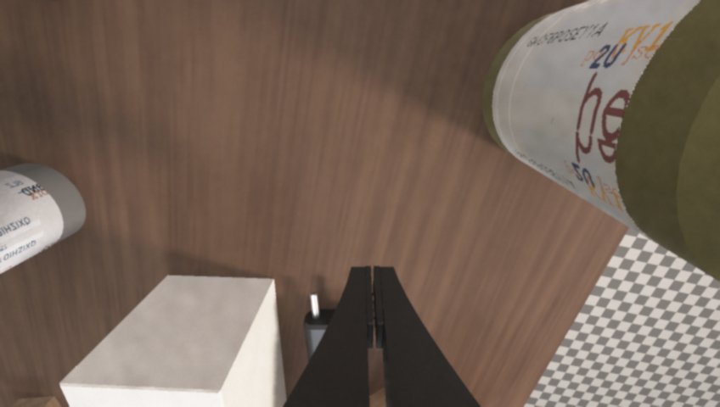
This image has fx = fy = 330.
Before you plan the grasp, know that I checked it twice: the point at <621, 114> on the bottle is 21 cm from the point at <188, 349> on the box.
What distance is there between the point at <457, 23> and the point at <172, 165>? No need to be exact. Roughly 19 cm.
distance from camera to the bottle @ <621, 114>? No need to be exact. Roughly 8 cm.
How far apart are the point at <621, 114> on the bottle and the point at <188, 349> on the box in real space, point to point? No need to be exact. 21 cm.
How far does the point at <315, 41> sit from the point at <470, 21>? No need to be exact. Roughly 8 cm.
